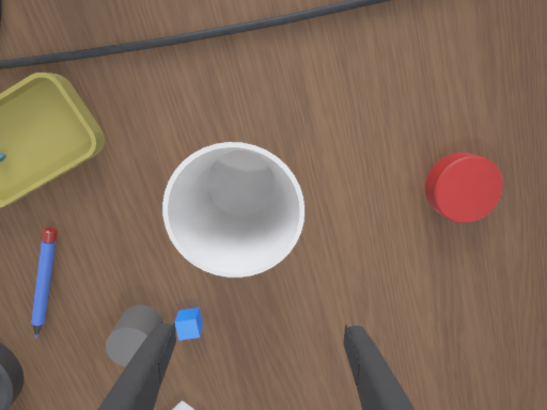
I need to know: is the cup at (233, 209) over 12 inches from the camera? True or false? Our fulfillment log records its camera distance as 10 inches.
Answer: false
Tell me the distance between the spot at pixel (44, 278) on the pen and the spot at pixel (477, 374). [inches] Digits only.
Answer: 13
